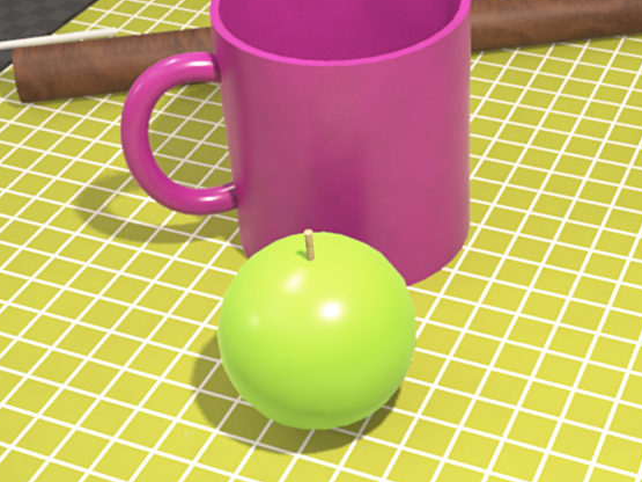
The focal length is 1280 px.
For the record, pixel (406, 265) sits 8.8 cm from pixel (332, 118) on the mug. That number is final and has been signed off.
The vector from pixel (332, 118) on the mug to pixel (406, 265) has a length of 8.8 cm.
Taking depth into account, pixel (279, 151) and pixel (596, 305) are 15.7 cm apart.
